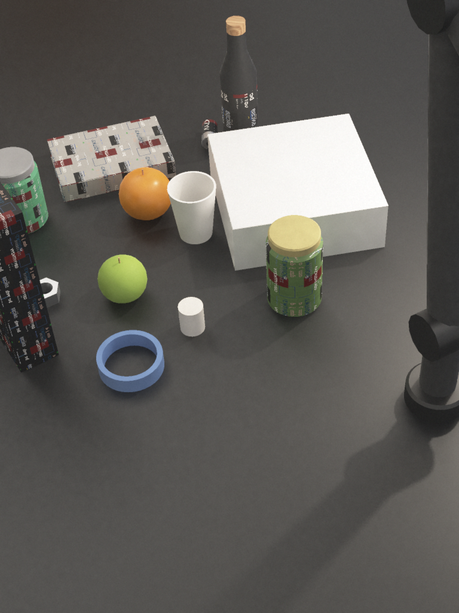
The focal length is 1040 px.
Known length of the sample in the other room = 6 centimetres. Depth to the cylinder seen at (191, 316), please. approx. 144.5 centimetres
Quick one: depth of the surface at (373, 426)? approx. 135.4 centimetres
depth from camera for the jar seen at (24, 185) approx. 156.8 centimetres
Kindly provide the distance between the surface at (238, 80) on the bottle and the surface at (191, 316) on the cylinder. approx. 43.3 centimetres
